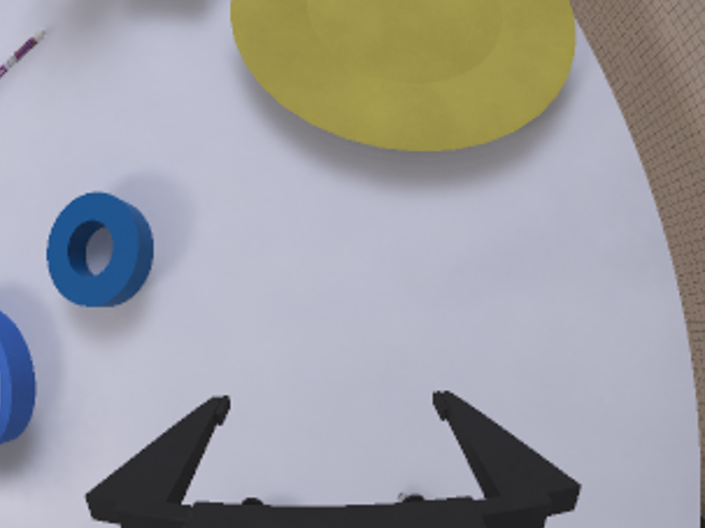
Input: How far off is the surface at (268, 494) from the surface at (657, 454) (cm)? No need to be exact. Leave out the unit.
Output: 24
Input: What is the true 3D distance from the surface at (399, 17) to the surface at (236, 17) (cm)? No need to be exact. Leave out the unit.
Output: 10
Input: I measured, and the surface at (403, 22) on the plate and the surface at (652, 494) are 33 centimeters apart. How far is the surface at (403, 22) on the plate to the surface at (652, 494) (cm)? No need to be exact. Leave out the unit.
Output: 33
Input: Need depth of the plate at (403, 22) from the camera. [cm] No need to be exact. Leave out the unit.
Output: 24
